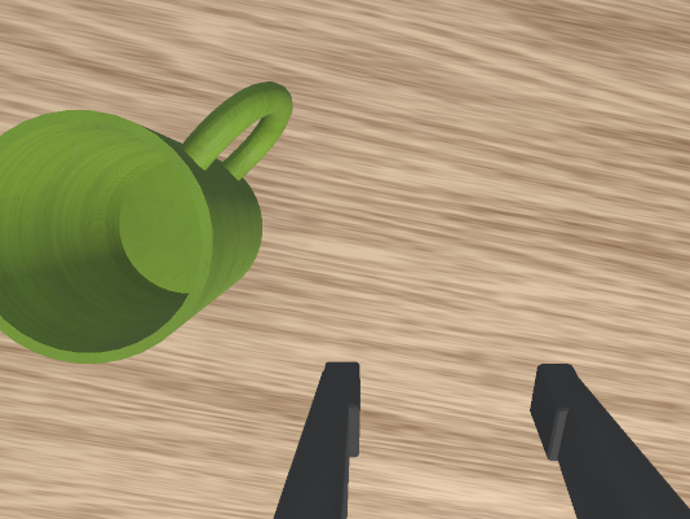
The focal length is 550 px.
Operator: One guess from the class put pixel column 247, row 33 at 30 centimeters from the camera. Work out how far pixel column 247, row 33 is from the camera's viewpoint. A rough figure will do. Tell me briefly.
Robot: About 25 centimeters.
